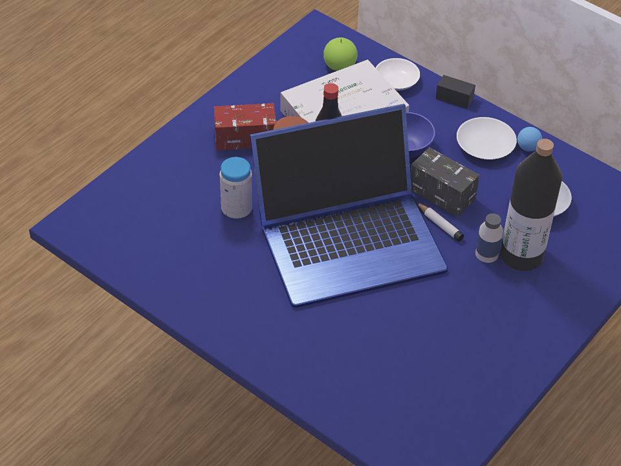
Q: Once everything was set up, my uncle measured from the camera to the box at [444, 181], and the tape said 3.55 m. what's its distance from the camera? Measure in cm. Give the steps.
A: Distance ≈ 355.0 cm (from the question)
No estimate is needed, so the answer is 355.0 cm.
